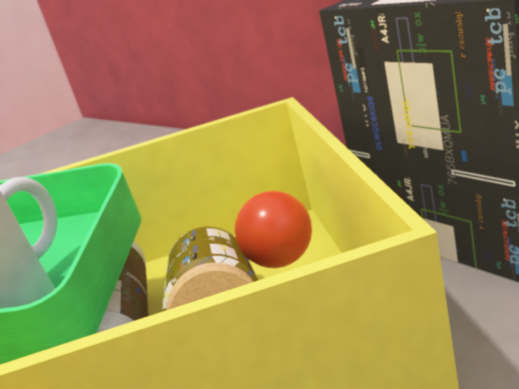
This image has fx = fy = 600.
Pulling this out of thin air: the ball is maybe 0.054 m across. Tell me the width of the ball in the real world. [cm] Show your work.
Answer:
Depth: about 42.7 cm
Edges: (234, 229), (311, 229)
Span in pixels = 311 - 234 = 77 px
Physical span = depth * span in pixels / focal length = 42.7 * 77 / 600 = 5.5 cm
